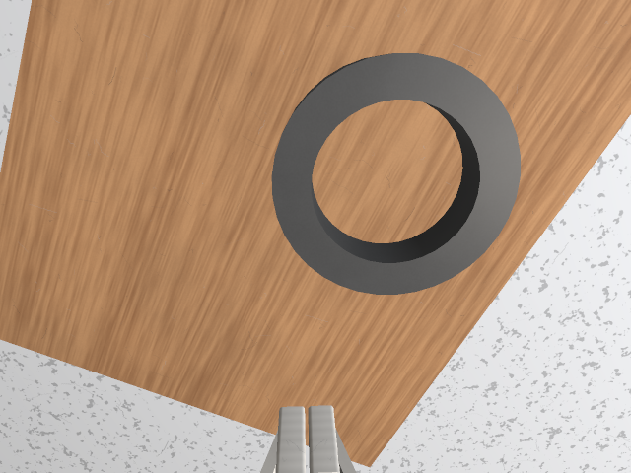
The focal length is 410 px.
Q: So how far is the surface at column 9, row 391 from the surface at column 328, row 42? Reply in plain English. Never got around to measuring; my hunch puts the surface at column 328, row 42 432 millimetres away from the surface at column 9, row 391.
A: My estimate is 286 millimetres.
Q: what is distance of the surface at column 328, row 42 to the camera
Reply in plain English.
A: Around 186 millimetres.
